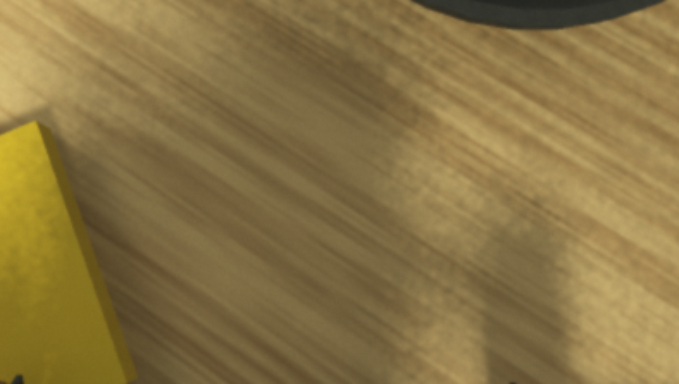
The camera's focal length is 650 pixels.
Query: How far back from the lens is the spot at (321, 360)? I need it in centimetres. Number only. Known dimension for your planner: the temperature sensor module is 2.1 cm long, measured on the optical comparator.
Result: 12.5
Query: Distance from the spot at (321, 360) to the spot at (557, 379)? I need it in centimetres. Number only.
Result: 4.3
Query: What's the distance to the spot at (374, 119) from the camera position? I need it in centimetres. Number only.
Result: 13.1
